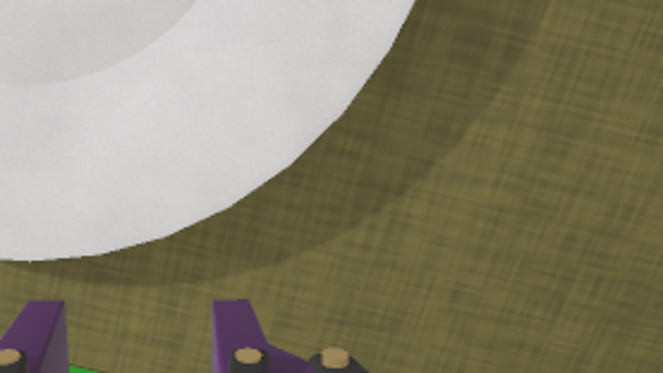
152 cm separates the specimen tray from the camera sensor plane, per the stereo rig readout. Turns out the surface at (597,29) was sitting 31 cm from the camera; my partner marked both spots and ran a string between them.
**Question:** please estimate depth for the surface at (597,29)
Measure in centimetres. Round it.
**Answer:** 31 cm.

